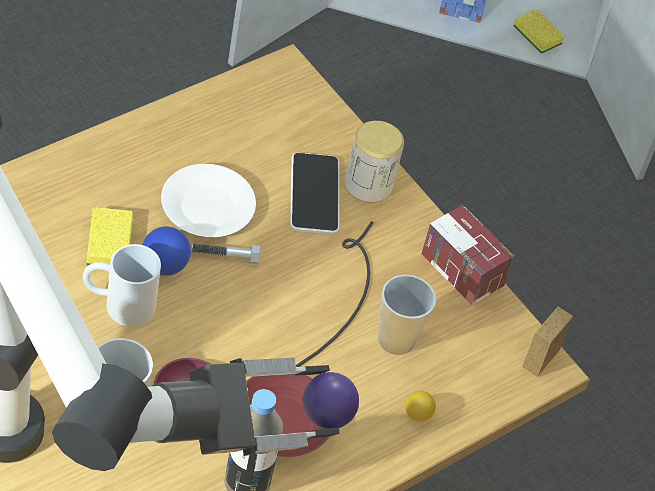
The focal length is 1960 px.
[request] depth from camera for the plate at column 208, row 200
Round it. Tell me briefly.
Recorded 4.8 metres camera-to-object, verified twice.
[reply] 4.8 metres from the camera.
